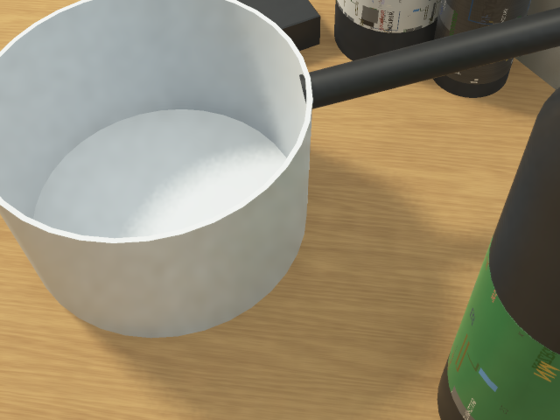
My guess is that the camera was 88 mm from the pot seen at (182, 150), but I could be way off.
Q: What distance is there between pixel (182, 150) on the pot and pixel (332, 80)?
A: ~160 mm
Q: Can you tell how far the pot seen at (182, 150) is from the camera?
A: ~566 mm
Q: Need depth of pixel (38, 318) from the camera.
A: ~492 mm
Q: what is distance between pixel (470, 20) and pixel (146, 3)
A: ~224 mm
